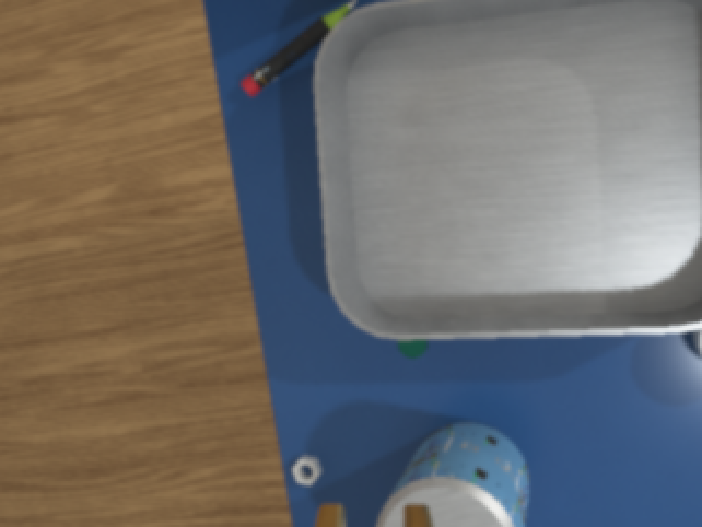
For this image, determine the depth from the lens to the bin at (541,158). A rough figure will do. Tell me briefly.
48 centimetres from the camera.
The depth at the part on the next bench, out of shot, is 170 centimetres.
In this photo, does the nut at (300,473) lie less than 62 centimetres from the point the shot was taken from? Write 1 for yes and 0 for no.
1
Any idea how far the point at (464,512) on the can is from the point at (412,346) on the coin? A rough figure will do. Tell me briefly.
Somewhere around 13 centimetres.
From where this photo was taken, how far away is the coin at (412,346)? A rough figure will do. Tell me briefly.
51 centimetres or so.
